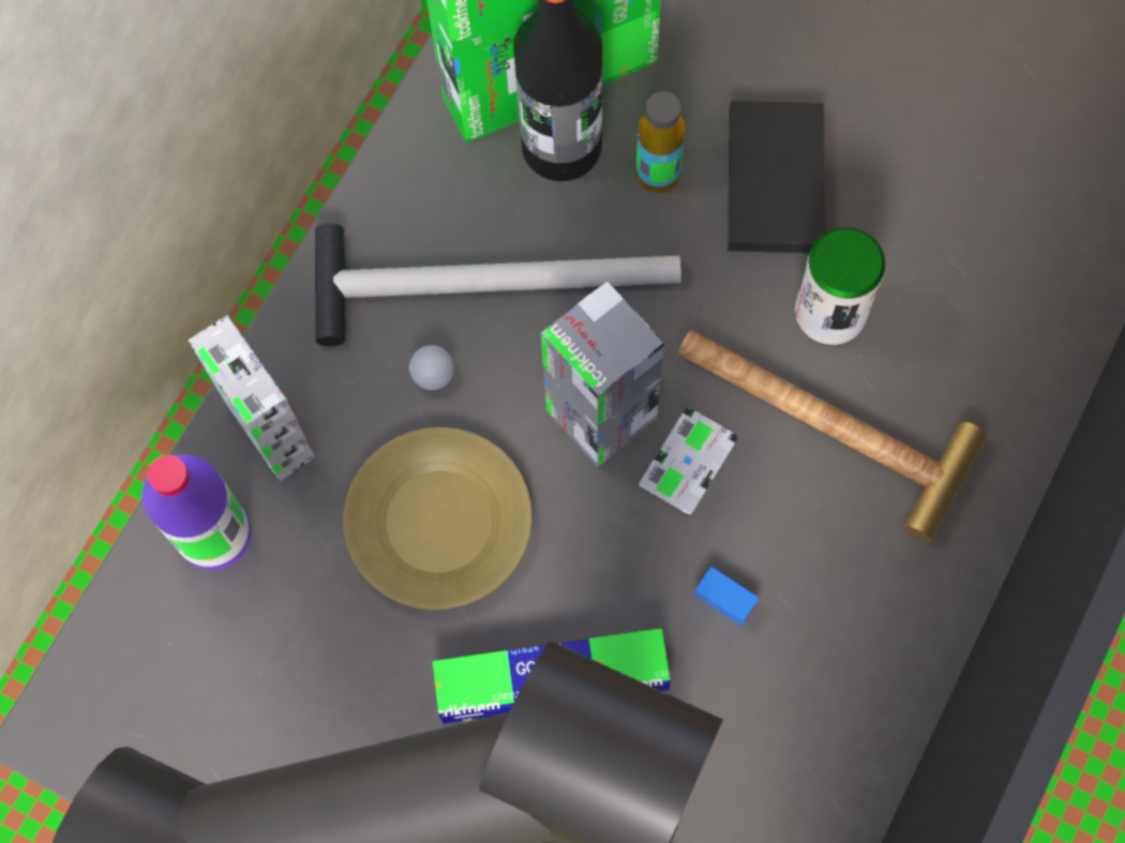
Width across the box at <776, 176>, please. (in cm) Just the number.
9

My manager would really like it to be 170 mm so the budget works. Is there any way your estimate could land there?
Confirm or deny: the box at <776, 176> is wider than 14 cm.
no

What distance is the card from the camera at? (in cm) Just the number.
167

